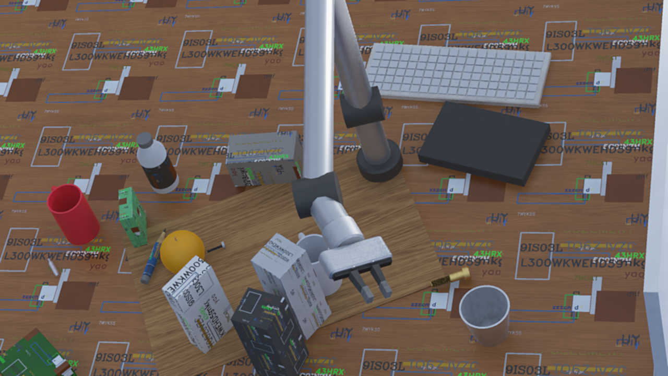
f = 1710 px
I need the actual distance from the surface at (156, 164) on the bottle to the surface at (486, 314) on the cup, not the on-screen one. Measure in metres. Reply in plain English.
Straight line: 0.71m.
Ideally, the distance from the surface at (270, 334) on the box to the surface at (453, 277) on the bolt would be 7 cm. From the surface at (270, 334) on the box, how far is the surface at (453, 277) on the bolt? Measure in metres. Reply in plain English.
approx 0.37m
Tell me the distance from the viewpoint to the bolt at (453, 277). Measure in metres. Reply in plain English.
The camera is 3.02m from the bolt at (453, 277).
